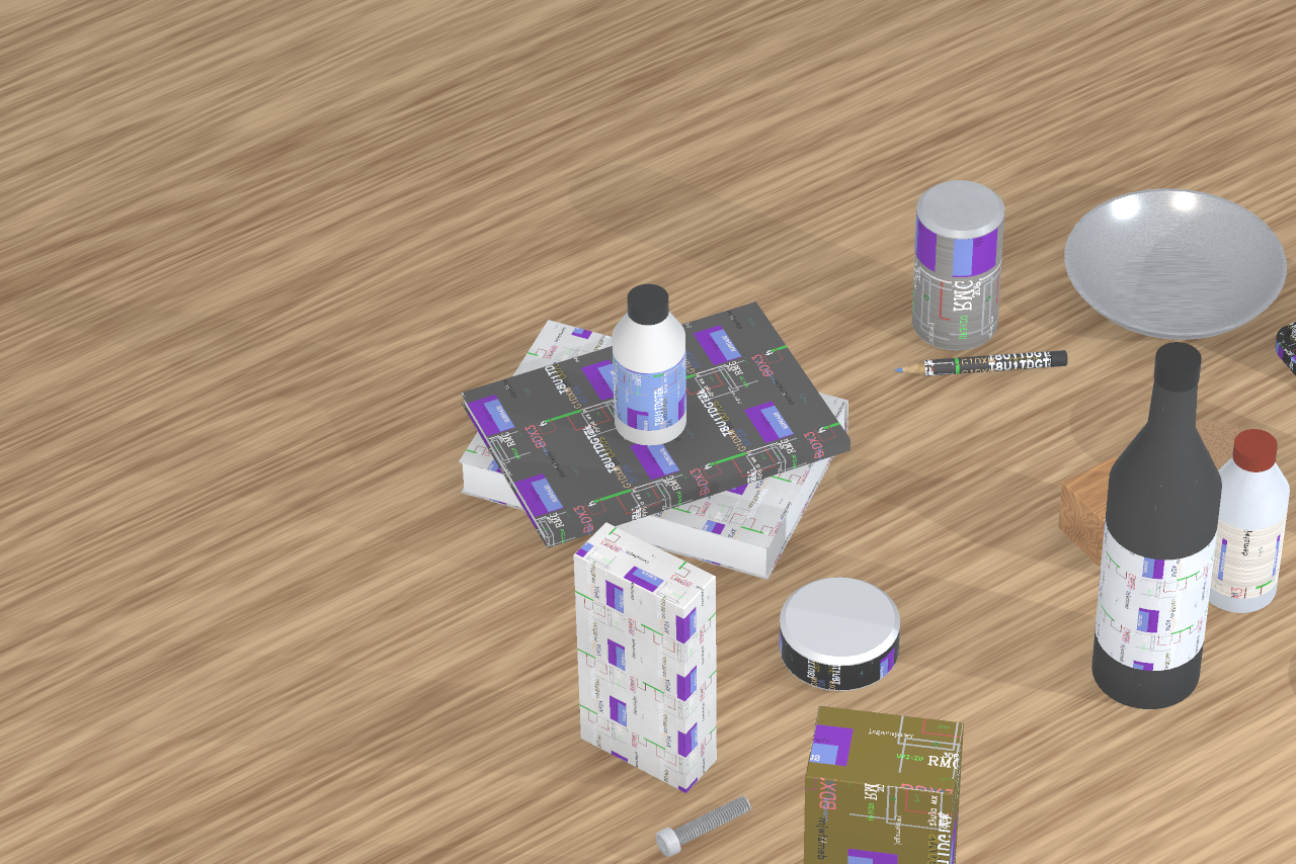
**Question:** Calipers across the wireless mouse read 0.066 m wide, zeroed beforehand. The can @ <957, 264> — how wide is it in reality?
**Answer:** My estimate is 0.06 m.

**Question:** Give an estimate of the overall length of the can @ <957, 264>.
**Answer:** It comes to about 0.13 m.

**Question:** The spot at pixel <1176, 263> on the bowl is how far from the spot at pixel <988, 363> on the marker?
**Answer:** approx 0.19 m

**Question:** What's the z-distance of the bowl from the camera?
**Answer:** 3.13 m.

